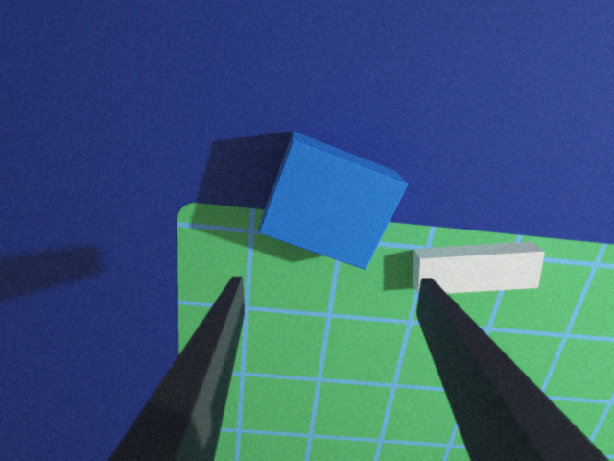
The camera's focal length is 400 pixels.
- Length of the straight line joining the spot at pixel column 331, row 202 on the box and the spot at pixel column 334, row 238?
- About 2 cm
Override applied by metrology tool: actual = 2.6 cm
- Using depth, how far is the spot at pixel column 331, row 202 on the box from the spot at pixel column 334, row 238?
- 2.6 cm
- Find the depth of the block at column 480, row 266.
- About 30.3 cm
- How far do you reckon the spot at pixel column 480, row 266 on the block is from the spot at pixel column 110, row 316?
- About 30.1 cm
